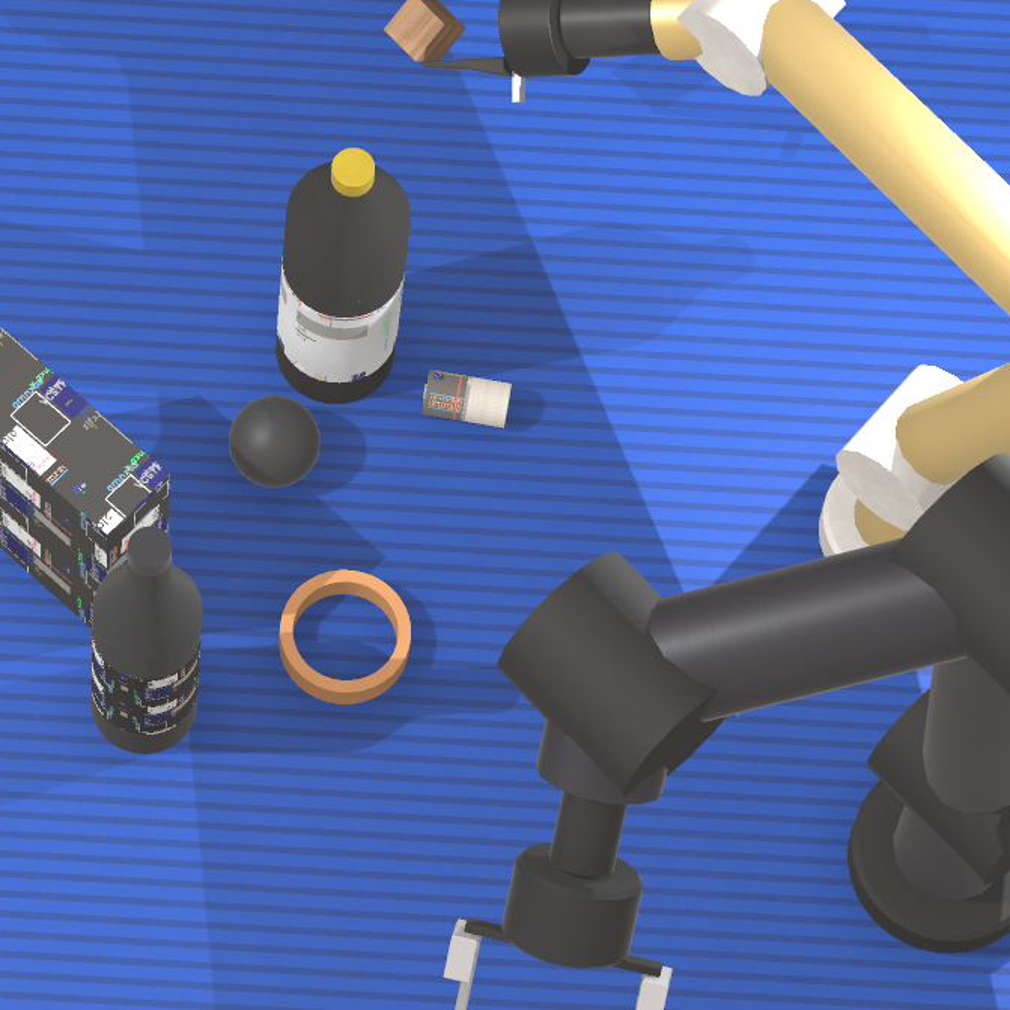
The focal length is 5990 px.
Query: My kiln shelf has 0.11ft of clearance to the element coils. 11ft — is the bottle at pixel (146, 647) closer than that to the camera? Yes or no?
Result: no
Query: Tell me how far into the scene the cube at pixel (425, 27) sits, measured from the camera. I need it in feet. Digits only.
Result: 14
